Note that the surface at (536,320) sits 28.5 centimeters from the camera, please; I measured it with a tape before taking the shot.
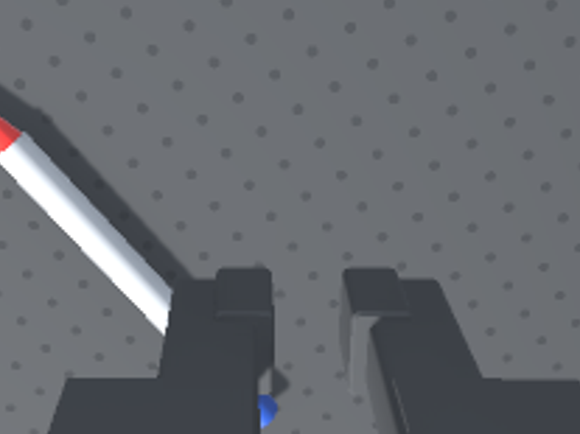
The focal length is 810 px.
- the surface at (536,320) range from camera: 28.5 centimeters
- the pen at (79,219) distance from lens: 24.5 centimeters
